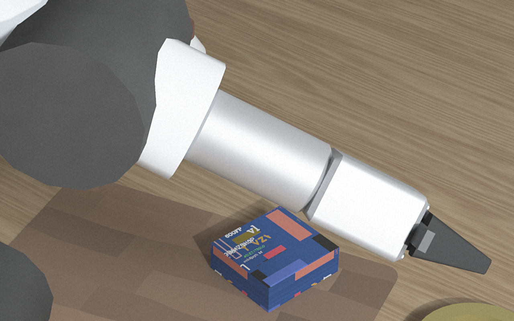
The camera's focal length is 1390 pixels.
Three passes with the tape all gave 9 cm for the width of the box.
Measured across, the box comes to 9 cm.
